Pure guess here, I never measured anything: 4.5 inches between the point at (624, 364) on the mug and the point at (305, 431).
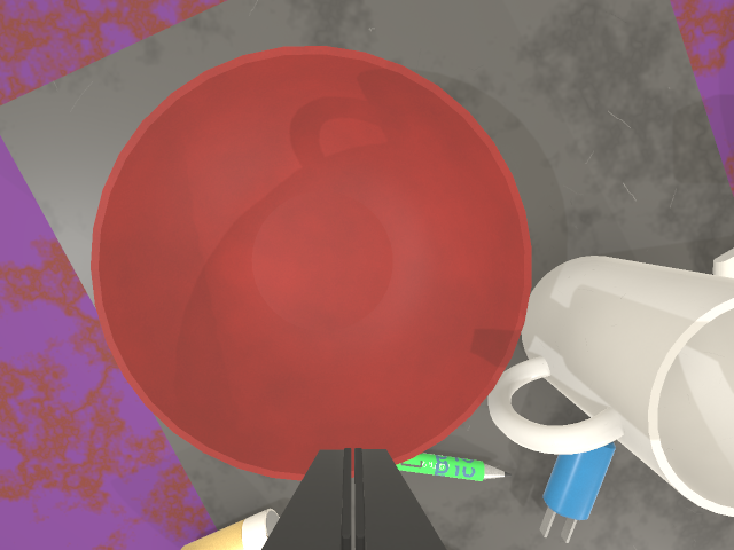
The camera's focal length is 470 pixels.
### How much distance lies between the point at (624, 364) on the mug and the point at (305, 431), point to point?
5.3 inches

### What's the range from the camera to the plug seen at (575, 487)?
9.6 inches

